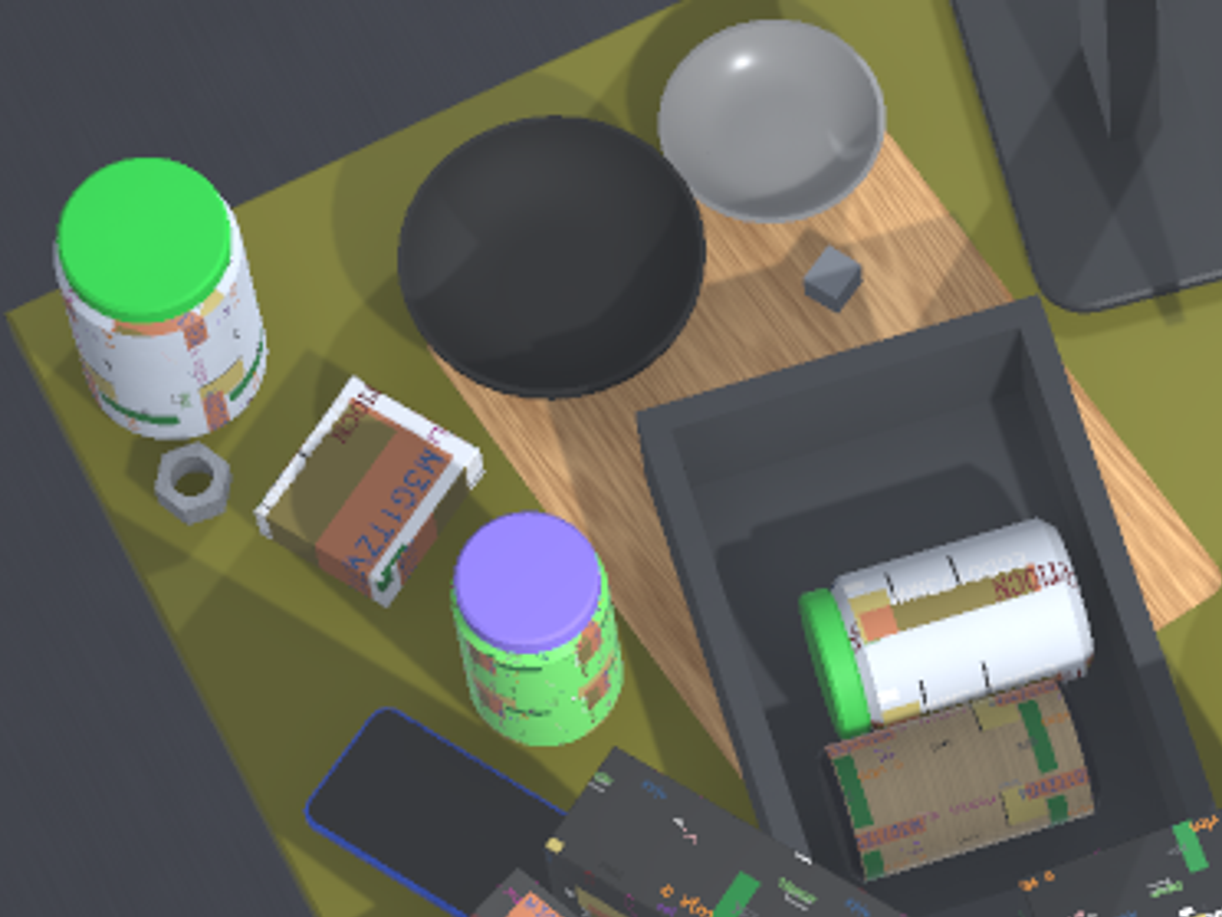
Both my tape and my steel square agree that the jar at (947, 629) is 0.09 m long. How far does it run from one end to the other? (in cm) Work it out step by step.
Physical size ≈ 9.0 cm (as stated)
There's nothing to calculate: the length is 9.0 cm.
